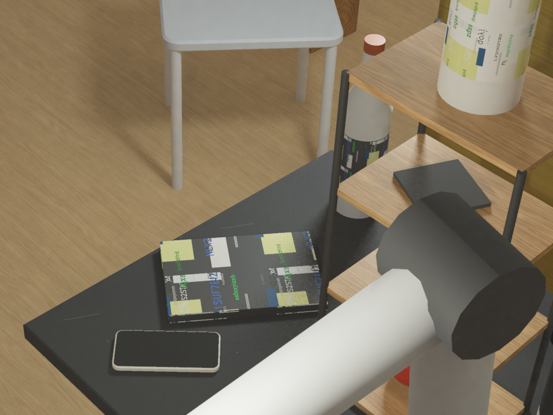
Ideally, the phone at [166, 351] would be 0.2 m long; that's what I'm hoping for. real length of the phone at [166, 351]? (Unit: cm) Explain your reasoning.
Depth ≈ 157.0 cm
Edge pixels: (113, 350), (219, 352)
Size in pixels = √((219 − 113)² + (352 − 350)²) = 106 px
Focal length ≈ 1170 px
Real size = depth × size in pixels / focal length = 157.0 × 106 / 1170 = 14.2 cm
